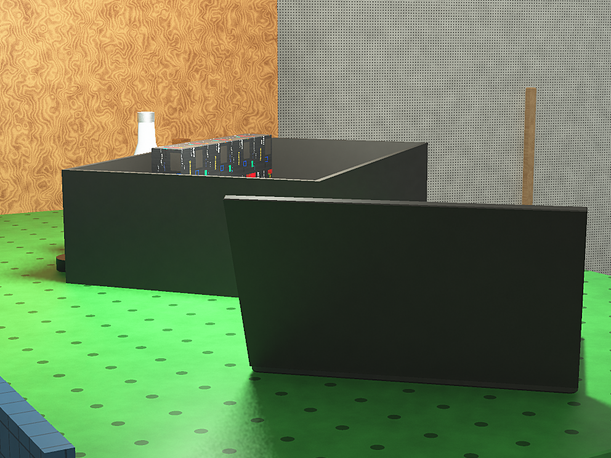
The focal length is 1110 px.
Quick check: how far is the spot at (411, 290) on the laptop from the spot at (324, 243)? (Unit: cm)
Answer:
approximately 10 centimeters
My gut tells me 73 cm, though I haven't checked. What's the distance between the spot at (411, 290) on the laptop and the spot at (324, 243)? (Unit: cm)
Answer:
approximately 10 centimeters
